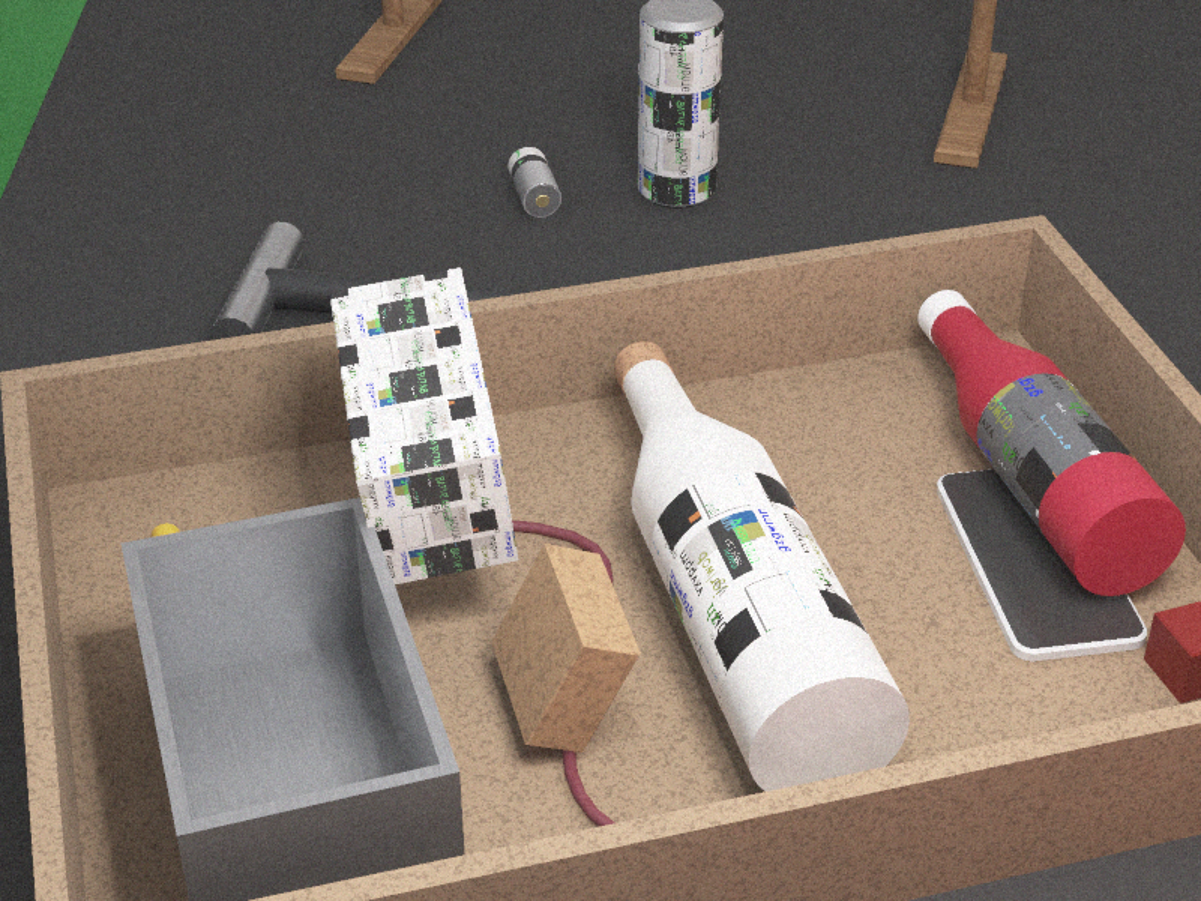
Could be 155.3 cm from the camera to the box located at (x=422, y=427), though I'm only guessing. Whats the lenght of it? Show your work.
Distance from the camera ≈ 97.8 cm
Edge pixels: (394, 281), (447, 572)
Apparent size = √((447 − 394)² + (572 − 281)²) = 296 px
Focal length ≈ 2000 px
True size = distance from the camera × apparent size ÷ focal length = 97.8 × 296 ÷ 2000 = 14.5 cm
